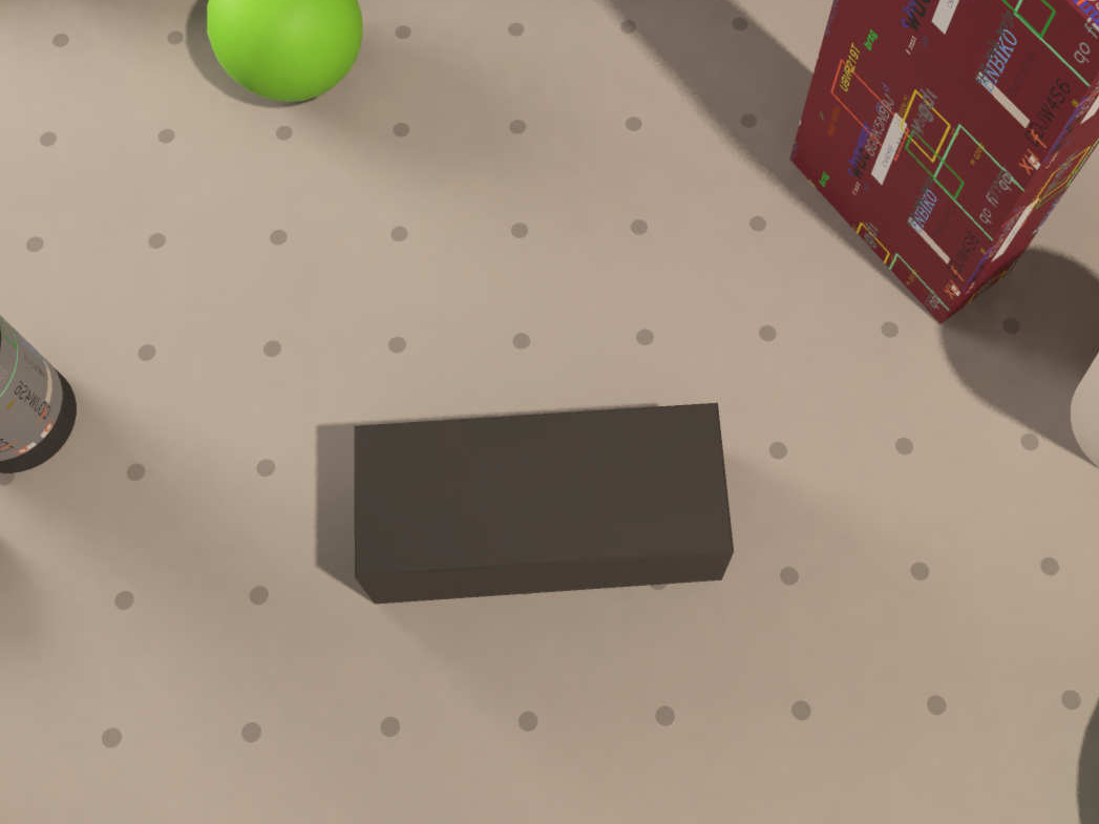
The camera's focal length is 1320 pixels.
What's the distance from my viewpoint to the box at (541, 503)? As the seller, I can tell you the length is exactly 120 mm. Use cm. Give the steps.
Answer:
Physical size = 12.0 cm (from the question)
Opposite edges: (355, 515), (726, 492)
Size in the image = √((726 - 355)² + (515 - 492)²) = 372 px
Depth = focal length · physical size / size in the image = 1320 · 12.0 / 372 = 42.6 cm
